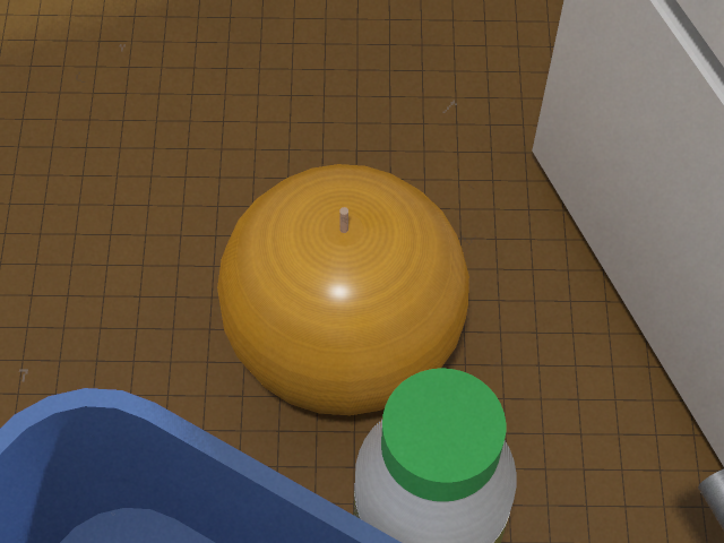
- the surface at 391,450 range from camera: 33.3 cm
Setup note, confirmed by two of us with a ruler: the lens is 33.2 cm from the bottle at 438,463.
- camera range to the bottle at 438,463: 33.2 cm
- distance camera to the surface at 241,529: 40.4 cm
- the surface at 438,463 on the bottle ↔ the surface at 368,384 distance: 8.3 cm
